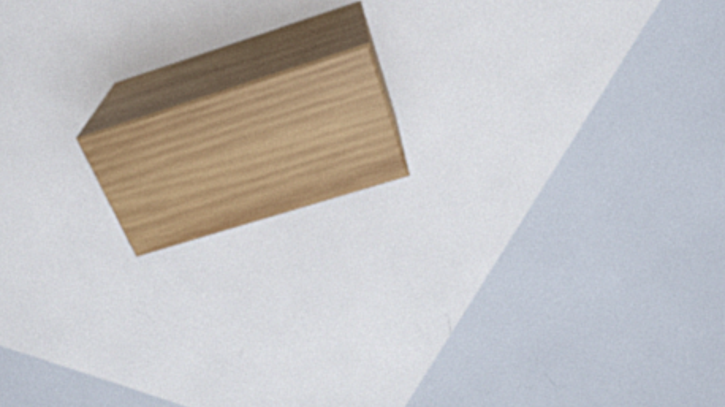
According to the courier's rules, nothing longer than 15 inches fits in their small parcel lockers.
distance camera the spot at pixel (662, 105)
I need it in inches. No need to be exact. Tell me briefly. Estimated at 15 inches.
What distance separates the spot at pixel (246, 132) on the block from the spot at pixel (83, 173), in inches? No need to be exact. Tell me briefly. ~5 inches
